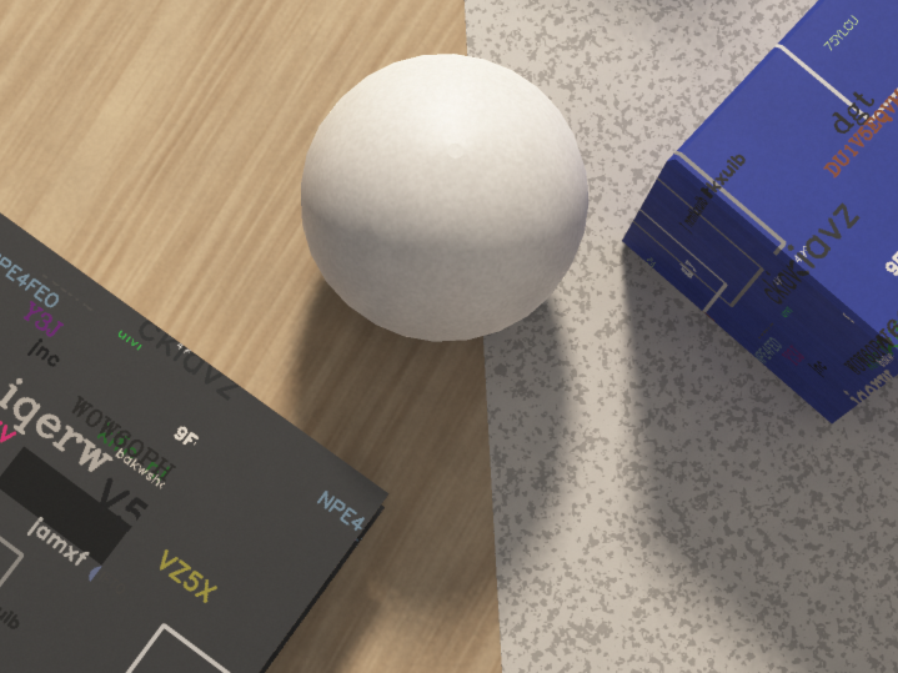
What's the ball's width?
4.2 centimeters.
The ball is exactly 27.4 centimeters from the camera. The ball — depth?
27.4 centimeters.
